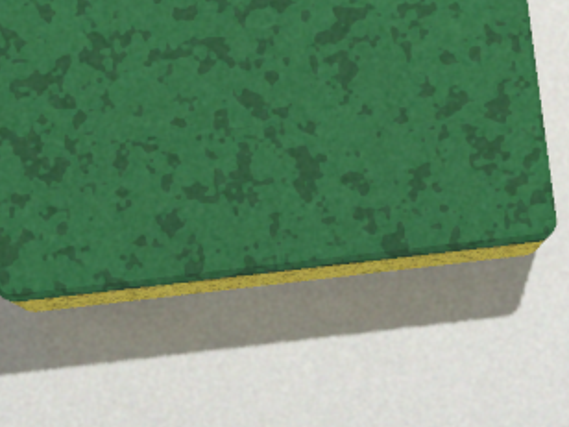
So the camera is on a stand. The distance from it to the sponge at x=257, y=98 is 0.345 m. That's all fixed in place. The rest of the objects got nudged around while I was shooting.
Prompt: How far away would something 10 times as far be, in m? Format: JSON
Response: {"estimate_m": 3.45}

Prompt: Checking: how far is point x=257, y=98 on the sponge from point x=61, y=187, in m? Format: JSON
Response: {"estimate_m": 0.04}

